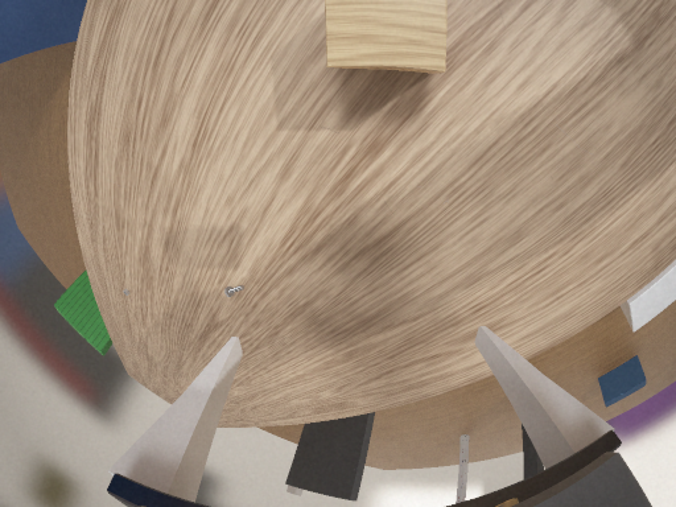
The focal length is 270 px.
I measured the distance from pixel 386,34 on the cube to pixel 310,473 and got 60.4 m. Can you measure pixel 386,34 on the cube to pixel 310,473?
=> That 60.4 m doesn't fit this picture. I'd estimate 60.4 inches.
